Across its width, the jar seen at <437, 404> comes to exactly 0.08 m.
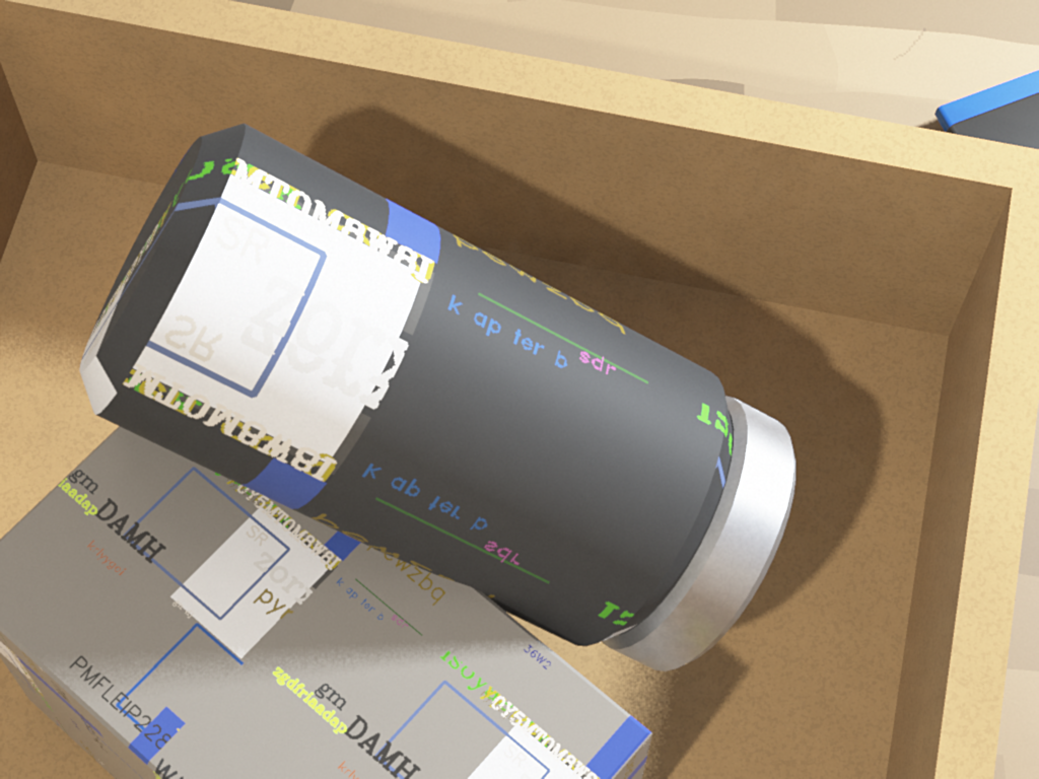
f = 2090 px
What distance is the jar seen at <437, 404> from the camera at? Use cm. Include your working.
Physical size = 8.0 cm (your figure)
Endpoints: (378, 550), (518, 270)
Apparent size = √((518 - 378)² + (550 - 270)²) = 313 px
Depth = focal length · physical size / apparent size = 2090 · 8.0 / 313 = 53.4 cm
